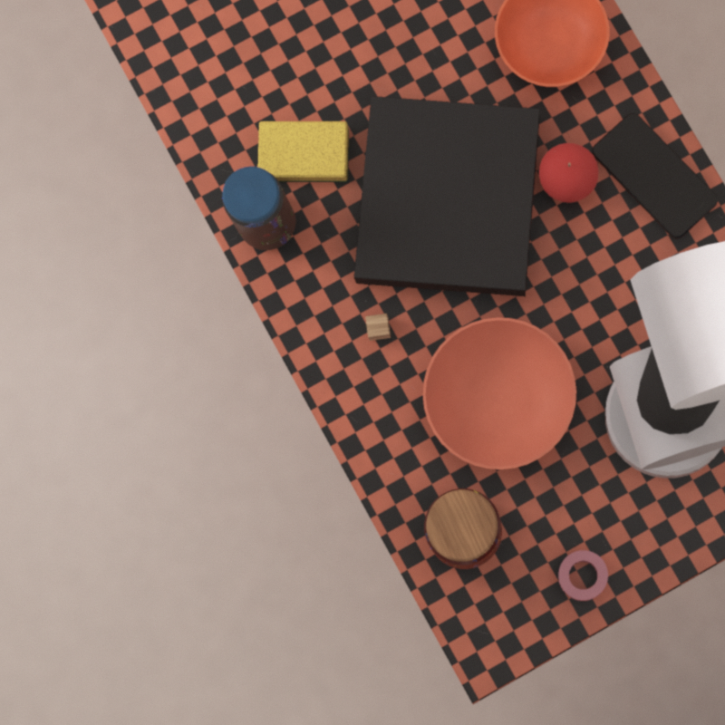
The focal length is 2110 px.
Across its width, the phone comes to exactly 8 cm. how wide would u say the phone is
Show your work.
Physical span ~ 8.0 cm (from the question)
So the width is 8.0 cm.
